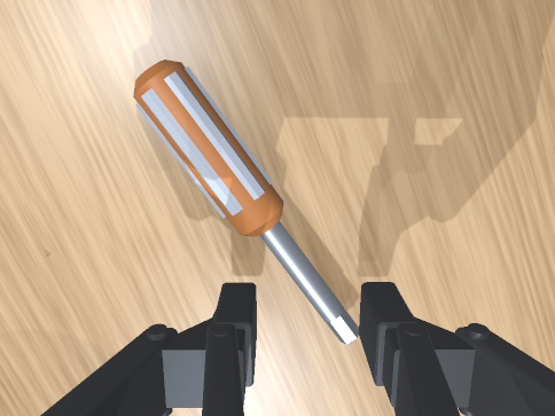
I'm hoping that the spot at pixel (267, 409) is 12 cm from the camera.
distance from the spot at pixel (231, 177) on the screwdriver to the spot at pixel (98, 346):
8.2 cm
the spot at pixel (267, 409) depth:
16.2 cm
